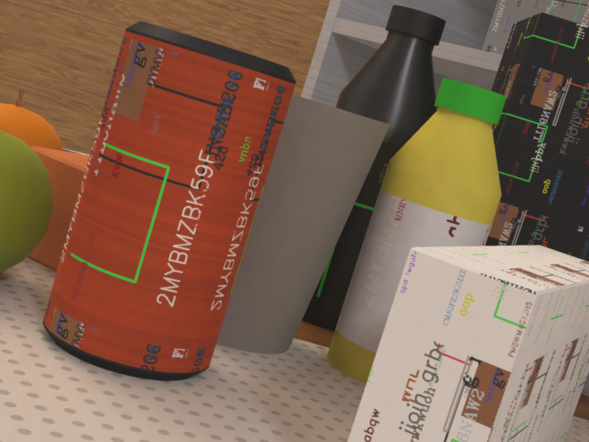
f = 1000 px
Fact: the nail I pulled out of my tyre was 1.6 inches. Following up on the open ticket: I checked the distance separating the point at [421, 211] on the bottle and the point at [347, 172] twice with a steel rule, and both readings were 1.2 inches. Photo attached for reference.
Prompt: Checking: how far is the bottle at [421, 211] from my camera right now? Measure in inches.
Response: about 14.1 inches

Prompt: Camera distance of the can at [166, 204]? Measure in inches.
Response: about 11.2 inches

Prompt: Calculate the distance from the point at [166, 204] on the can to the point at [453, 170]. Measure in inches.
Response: about 4.6 inches

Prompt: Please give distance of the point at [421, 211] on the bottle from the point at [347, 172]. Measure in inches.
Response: 1.2 inches

